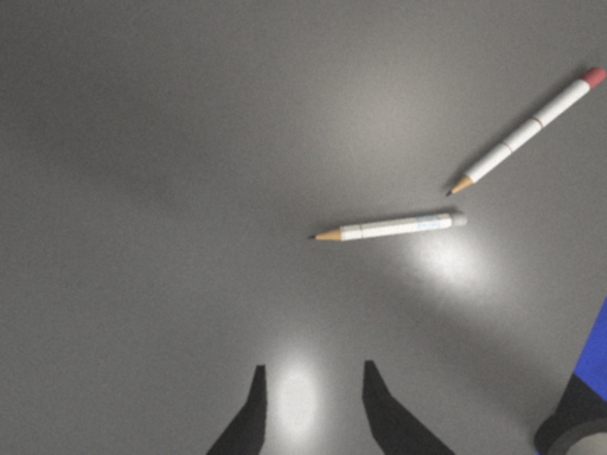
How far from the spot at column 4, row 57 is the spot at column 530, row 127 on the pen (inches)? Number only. 13.4
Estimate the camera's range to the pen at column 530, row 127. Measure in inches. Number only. 7.4
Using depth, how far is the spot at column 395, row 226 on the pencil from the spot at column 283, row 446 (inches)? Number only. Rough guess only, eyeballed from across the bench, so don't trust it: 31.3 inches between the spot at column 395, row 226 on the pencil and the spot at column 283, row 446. 10.4
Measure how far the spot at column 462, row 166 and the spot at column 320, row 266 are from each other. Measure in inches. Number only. 5.1
